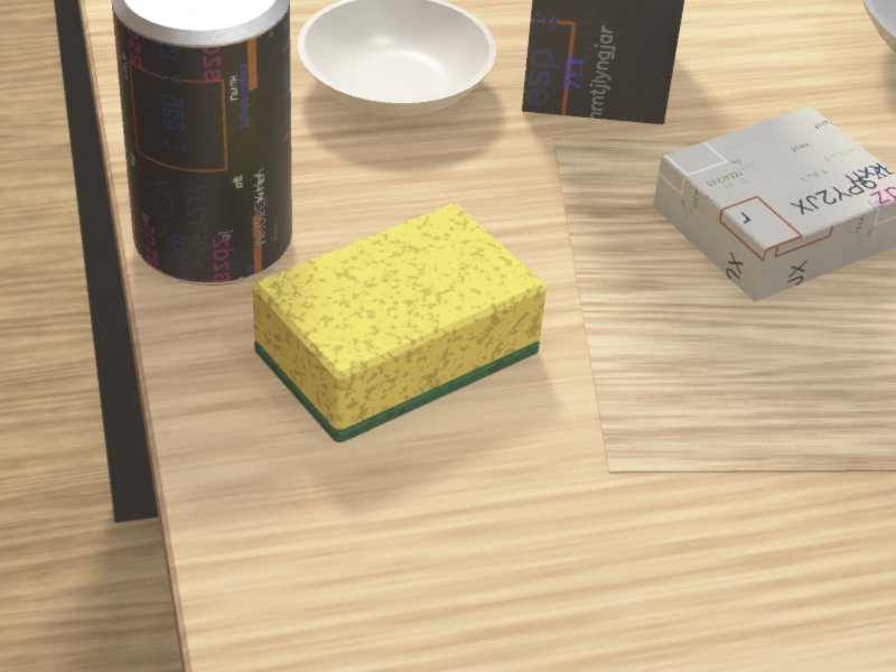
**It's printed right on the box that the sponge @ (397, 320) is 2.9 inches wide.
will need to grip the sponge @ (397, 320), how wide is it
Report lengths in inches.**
2.9 inches

